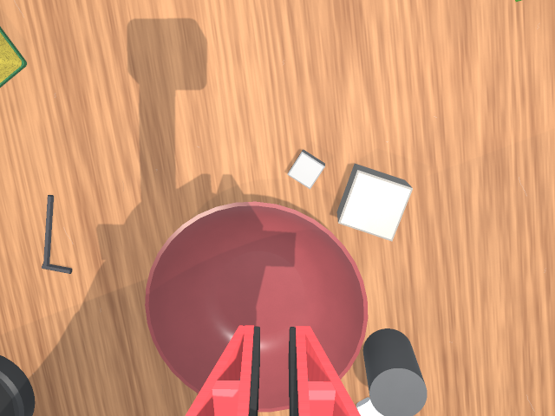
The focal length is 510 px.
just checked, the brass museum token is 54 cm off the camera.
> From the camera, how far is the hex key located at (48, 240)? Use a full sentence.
Measured from the camera, the hex key located at (48, 240) is 43.2 cm away.
